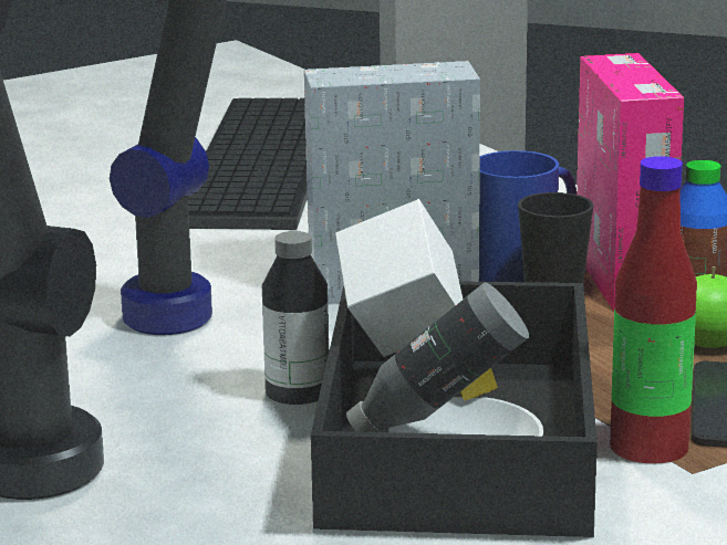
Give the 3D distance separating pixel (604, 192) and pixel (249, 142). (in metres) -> 0.56 m
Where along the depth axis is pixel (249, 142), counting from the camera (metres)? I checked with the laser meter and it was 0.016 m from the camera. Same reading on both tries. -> It looks closer to 2.22 m, so I'd double-check that 0.016 m.
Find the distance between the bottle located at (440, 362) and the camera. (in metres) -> 1.45 m
